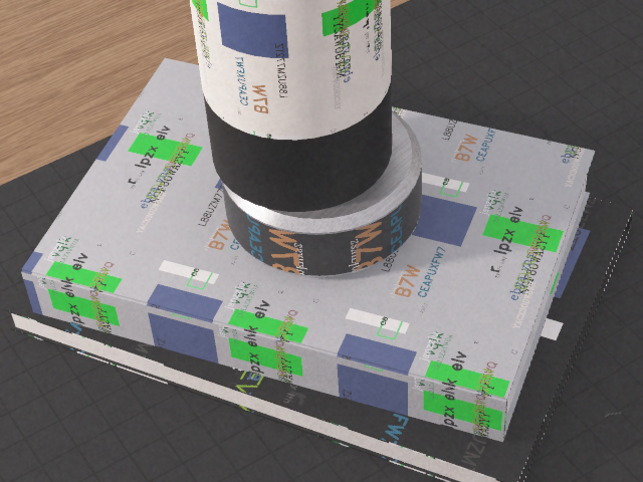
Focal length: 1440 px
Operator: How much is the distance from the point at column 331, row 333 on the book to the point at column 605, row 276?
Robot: 14.3 cm.
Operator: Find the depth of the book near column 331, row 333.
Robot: 58.3 cm.
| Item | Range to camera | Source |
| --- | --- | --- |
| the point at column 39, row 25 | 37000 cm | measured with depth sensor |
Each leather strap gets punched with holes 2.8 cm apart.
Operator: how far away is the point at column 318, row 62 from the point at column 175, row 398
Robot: 17.2 cm.
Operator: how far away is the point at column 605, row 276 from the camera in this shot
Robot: 65 cm.
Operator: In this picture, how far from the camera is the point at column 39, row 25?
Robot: That 37000 cm doesn't fit this picture. I'd estimate 191.8 cm.
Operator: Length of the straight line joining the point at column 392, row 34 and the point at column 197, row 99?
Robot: 14.1 cm.
